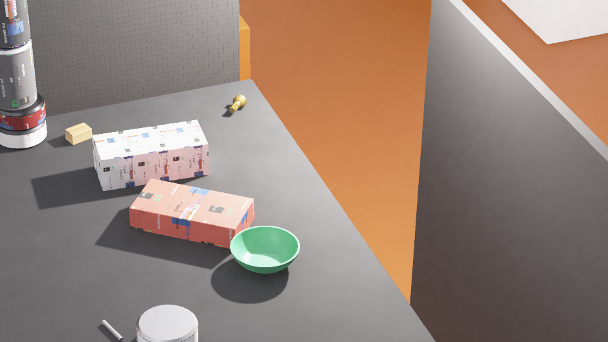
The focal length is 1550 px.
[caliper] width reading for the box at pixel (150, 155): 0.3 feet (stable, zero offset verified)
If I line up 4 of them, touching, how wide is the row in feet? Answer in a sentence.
It works out to 1.2 feet.
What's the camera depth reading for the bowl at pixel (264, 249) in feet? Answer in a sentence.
The distance between the lens and the bowl at pixel (264, 249) is 8.1 feet.
